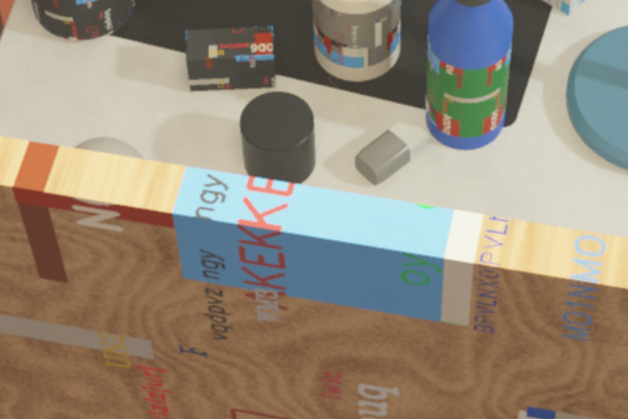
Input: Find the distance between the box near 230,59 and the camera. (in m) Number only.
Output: 1.306
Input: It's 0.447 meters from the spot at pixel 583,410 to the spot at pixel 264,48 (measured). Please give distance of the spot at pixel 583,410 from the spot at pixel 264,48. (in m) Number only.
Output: 0.447
